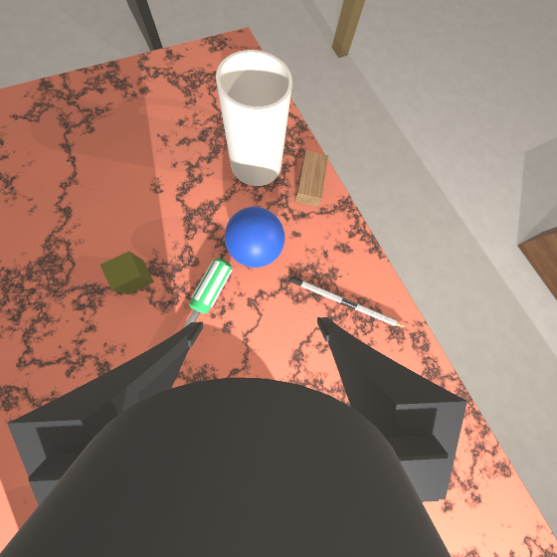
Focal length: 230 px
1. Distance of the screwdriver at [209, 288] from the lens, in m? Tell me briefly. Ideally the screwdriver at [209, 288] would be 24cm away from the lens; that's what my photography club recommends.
The camera is separated from the screwdriver at [209, 288] by 0.249 m.
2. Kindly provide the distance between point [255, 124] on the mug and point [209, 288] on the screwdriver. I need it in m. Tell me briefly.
Between point [255, 124] on the mug and point [209, 288] on the screwdriver, the distance is 0.169 m.
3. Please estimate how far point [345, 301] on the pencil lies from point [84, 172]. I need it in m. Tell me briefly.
The direct distance between point [345, 301] on the pencil and point [84, 172] works out to 0.368 m.
